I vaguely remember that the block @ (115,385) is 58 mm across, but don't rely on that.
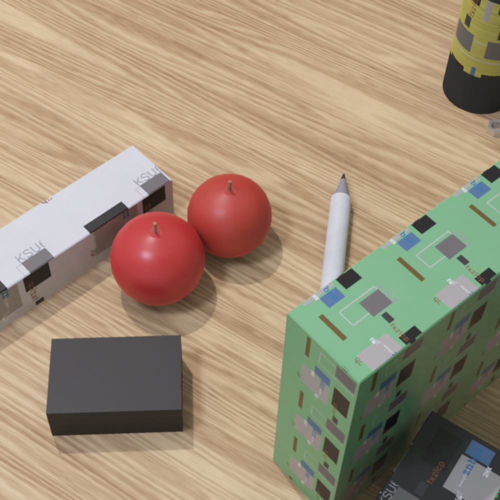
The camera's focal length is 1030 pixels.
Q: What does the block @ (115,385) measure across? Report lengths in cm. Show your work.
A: Depth ≈ 66.9 cm
Endpoints: (48, 387), (182, 383)
Size in pixels = sqrt((182 - 48)^2 + (387 - 383)^2) = 134 px
Real size = depth * size in pixels / focal length = 66.9 * 134 / 1030 = 8.7 cm
